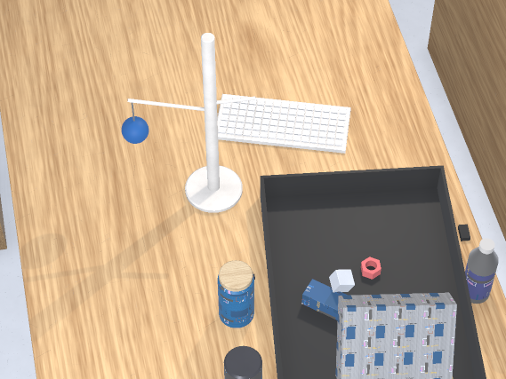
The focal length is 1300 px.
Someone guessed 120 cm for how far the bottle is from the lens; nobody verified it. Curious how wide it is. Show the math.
Depth ≈ 262.3 cm
Endpoints: (466, 267), (494, 274)
Span in pixels = √((494 - 466)² + (274 - 267)²) = 29 px
True span = depth · span in pixels / focal length = 262.3 · 29 / 1300 = 5.9 cm
